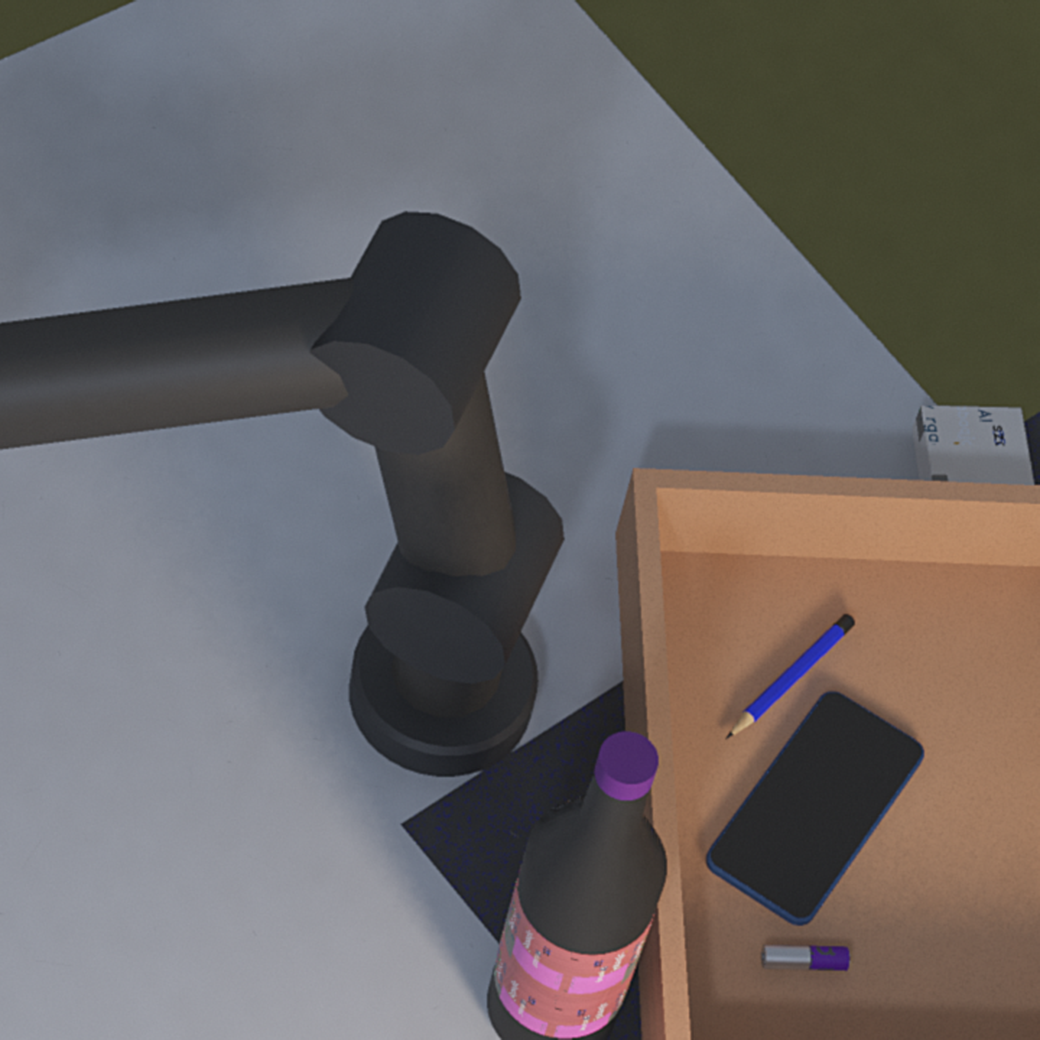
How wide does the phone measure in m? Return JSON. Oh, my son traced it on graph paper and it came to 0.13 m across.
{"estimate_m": 0.13}

